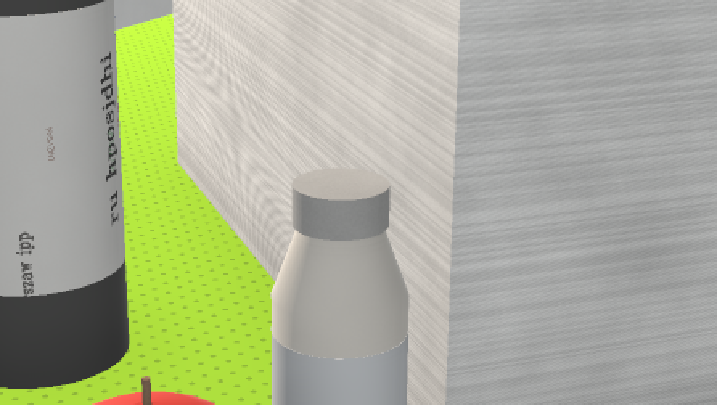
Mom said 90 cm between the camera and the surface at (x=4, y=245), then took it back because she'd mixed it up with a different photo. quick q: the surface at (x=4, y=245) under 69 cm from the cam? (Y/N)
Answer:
Y.
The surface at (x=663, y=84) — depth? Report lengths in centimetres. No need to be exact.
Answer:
Roughly 49 cm.
